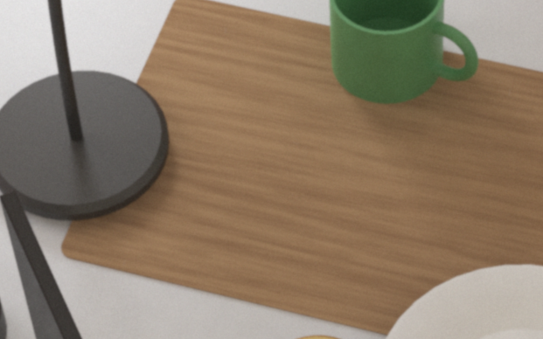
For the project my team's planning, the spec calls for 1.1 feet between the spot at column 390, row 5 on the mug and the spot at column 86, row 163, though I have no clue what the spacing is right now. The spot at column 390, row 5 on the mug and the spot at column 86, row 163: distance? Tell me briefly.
I get 0.9 feet.
